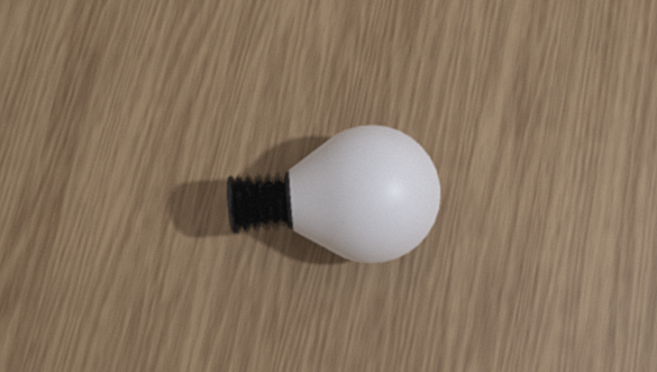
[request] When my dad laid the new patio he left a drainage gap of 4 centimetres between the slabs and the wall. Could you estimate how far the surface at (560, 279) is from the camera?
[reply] 36.6 centimetres
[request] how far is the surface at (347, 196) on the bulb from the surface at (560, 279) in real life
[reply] 11.9 centimetres
